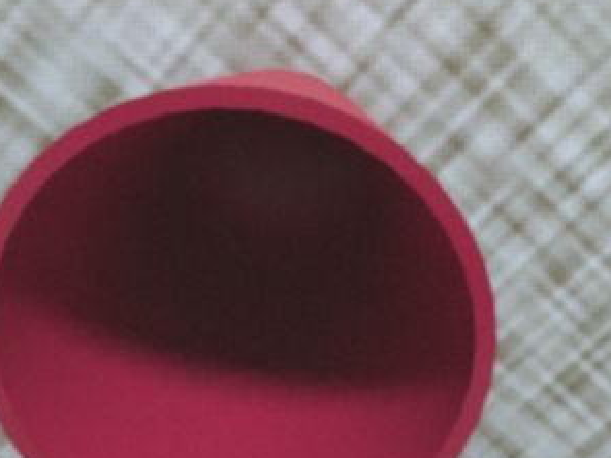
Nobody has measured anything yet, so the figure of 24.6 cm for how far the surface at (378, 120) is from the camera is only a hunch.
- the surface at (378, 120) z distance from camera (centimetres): 21.2
